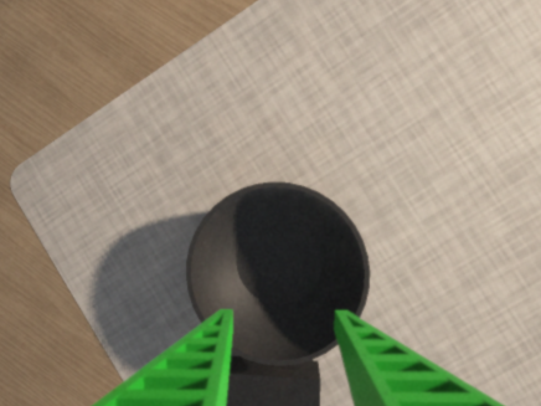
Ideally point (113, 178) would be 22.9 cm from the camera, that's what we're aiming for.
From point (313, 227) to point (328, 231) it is 1.1 cm.
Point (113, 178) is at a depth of 26.6 cm.
